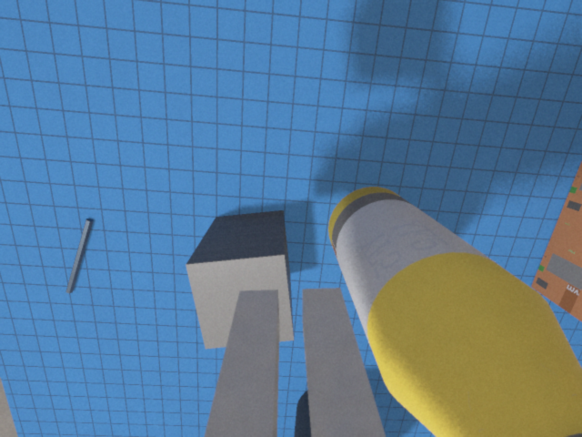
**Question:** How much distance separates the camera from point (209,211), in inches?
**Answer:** 7.4 inches

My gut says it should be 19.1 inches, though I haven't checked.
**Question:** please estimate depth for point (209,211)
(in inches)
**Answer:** 7.4 inches

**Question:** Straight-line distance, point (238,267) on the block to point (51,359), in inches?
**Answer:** 7.7 inches

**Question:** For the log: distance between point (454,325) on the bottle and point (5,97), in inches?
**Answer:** 9.1 inches

